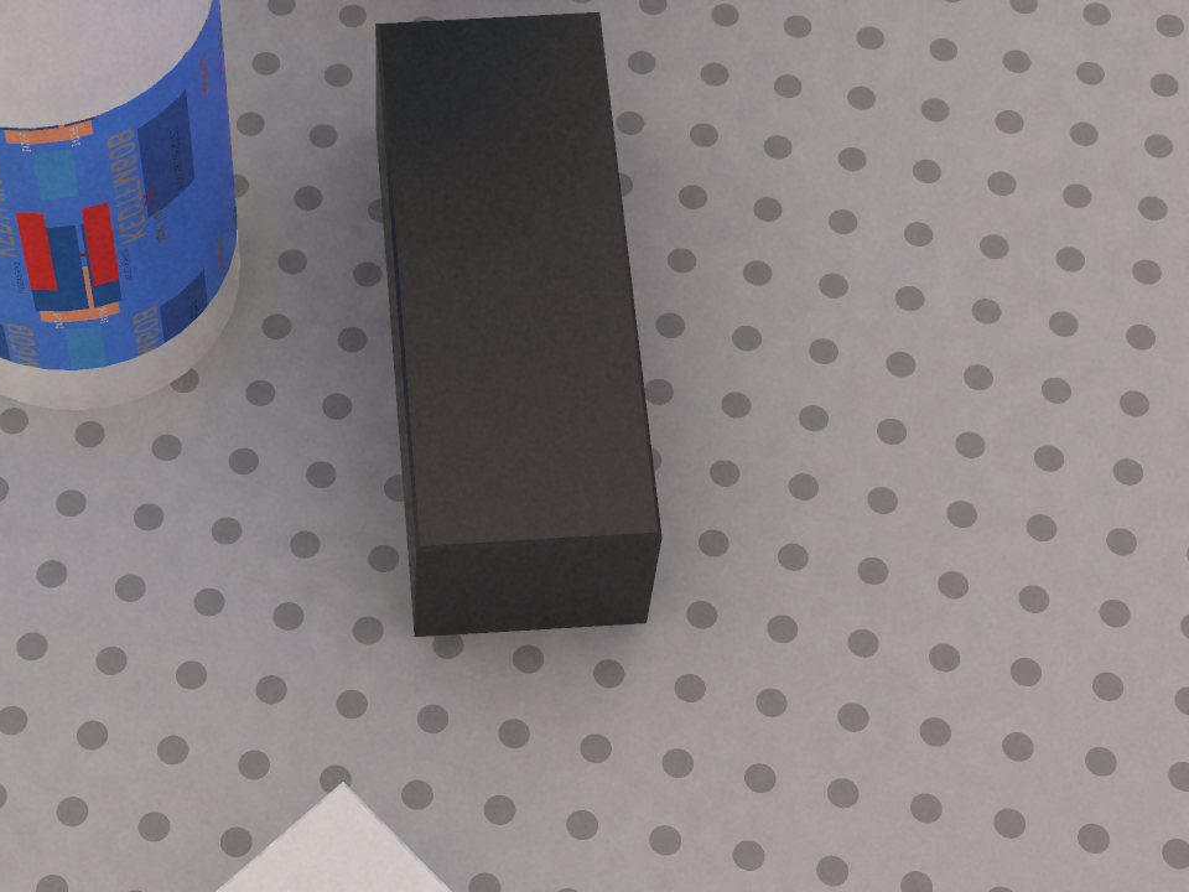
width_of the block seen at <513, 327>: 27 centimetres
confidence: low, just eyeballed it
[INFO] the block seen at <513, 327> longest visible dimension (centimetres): 11.1
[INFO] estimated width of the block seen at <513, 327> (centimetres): 4.2
